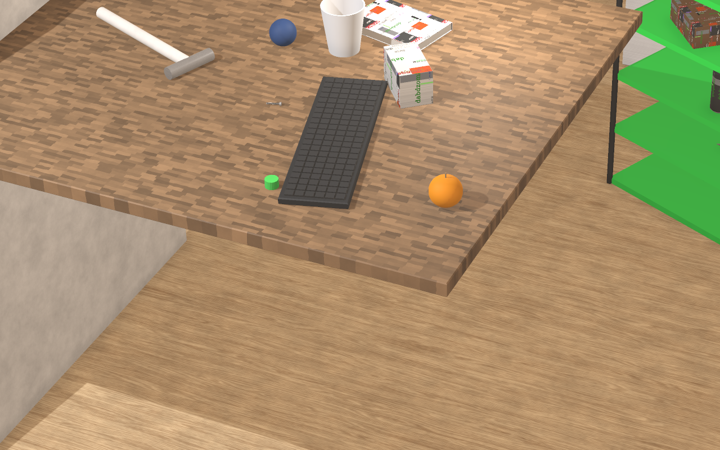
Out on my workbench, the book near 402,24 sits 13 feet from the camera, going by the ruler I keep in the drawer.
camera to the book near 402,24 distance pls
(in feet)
13 feet.

